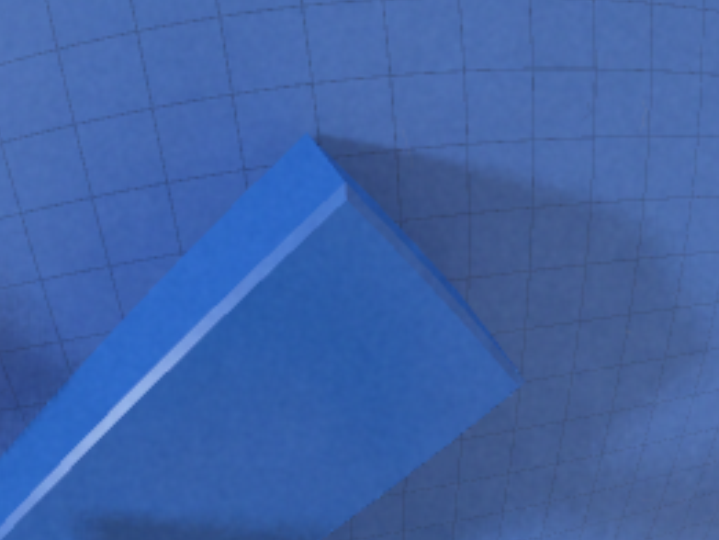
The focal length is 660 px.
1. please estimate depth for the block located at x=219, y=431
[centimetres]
10.4
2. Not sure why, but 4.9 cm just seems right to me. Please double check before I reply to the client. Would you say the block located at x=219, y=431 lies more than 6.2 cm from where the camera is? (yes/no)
Yes
